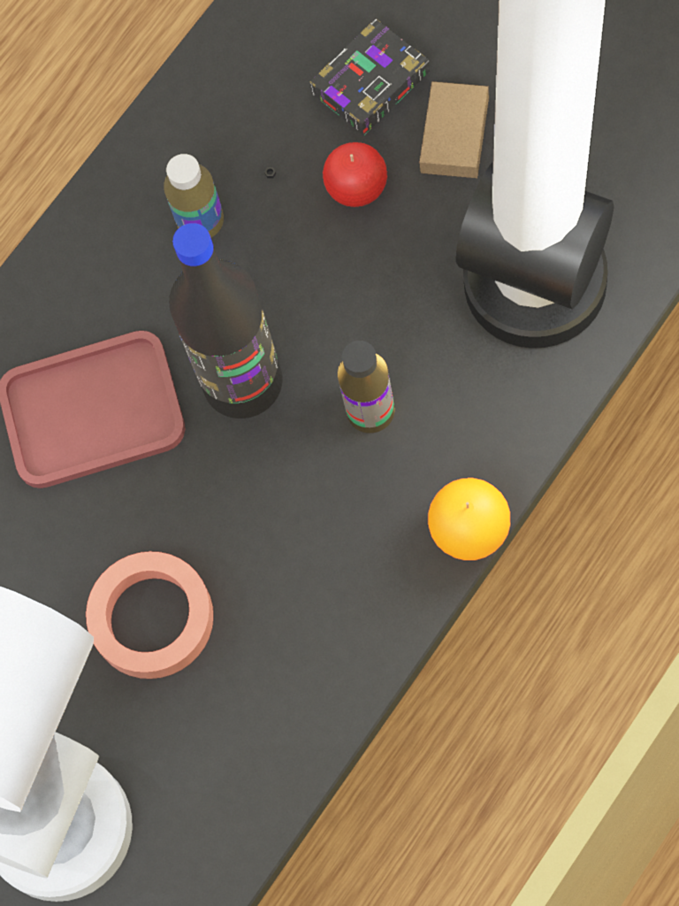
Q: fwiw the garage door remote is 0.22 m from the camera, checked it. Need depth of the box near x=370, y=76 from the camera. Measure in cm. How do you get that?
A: True size: about 9.7 cm
Edge pixels: (335, 110), (404, 41)
Size in pixels = sqrt((404 - 335)^2 + (110 - 41)^2) = 98 px
Focal length: about 2060 px
Depth = focal length * true size / size in pixels = 2060 * 9.7 / 98 = 203.9 cm
